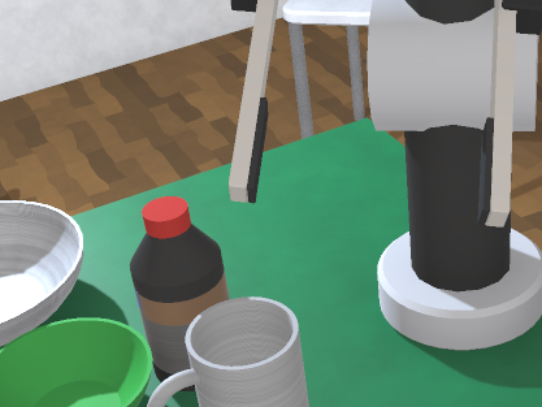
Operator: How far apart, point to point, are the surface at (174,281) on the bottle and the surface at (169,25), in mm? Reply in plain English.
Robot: Between the surface at (174,281) on the bottle and the surface at (169,25), the distance is 2620 millimetres.
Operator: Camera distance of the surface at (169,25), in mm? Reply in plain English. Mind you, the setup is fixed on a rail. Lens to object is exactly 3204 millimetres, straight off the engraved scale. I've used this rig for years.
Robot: In camera coordinates, the surface at (169,25) has a depth of 3204 millimetres.
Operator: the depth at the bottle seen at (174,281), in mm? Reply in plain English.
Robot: Relative to the camera, the bottle seen at (174,281) sits at a depth of 664 millimetres.
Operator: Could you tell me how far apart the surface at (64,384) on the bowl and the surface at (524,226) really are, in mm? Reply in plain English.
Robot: The vector from the surface at (64,384) on the bowl to the surface at (524,226) has a length of 1641 millimetres.
